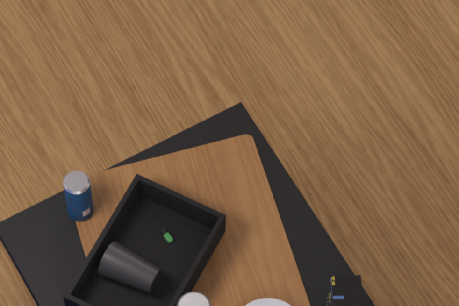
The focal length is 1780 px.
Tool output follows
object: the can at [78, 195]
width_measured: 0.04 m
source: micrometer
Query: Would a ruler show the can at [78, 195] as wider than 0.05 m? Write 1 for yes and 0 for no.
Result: 0
